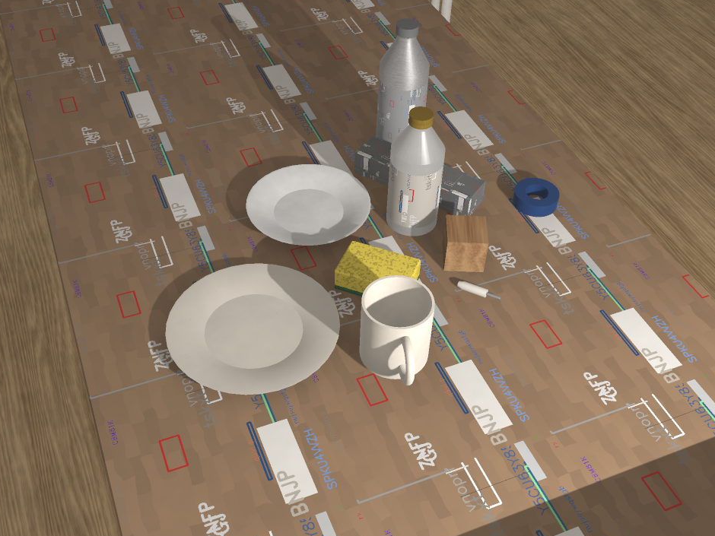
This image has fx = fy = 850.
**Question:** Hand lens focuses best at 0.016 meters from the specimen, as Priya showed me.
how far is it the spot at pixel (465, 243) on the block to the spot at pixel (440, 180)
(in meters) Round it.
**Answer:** 0.09 meters.

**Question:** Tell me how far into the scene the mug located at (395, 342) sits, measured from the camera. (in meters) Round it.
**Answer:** 0.92 meters.

